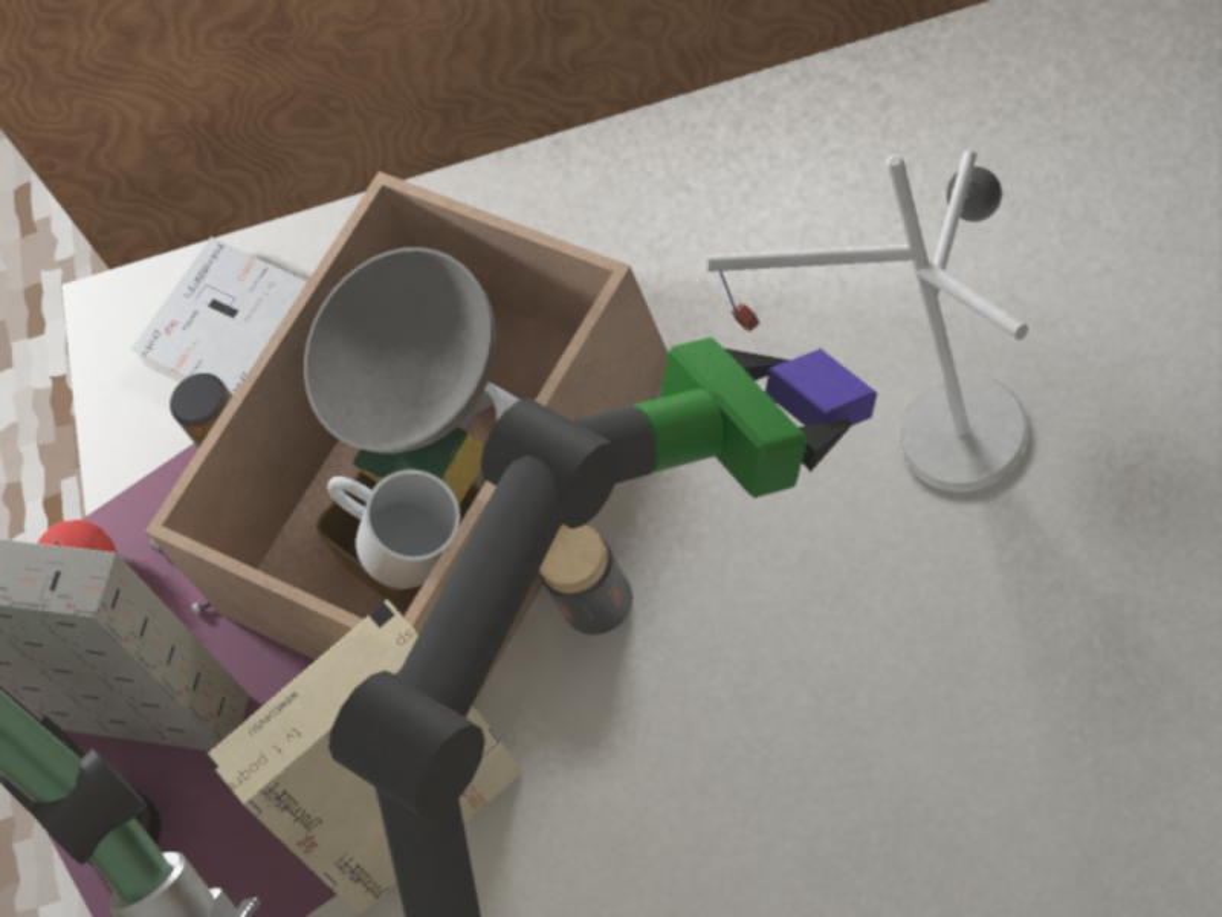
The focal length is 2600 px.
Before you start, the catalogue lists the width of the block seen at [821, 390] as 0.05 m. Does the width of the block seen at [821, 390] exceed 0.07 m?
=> no
